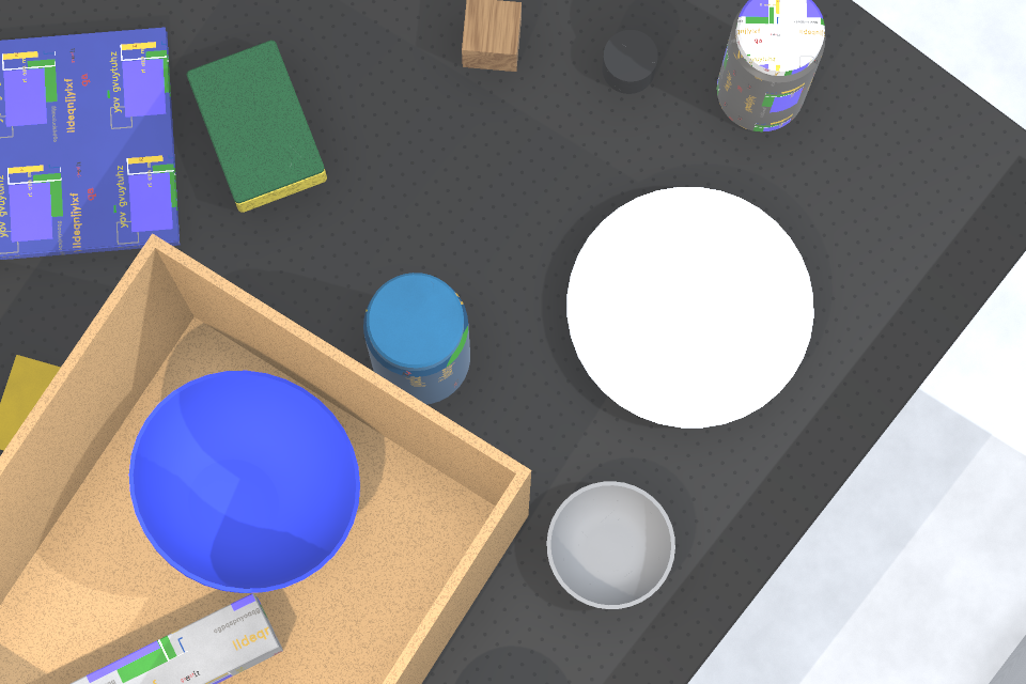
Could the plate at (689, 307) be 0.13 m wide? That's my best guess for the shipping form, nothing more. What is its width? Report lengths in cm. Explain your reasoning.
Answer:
Depth ≈ 187.9 cm
Endpoints: (568, 307), (812, 307)
Apparent size = 812 − 568 = 244 px
Focal length ≈ 2520 px
Real size = depth × apparent size / focal length = 187.9 × 244 / 2520 = 18.2 cm
